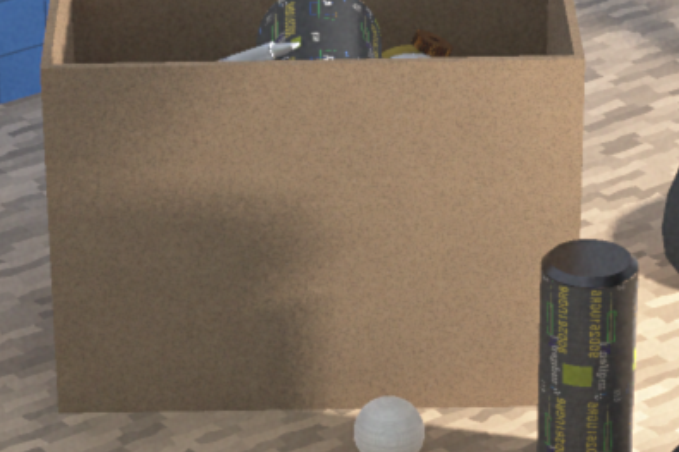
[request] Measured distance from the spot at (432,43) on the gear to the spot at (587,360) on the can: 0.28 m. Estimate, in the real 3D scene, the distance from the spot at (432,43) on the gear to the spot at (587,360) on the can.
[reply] Straight line: 0.28 m.
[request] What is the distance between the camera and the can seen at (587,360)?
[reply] That's 1.94 m.
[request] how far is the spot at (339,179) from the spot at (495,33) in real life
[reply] 0.23 m
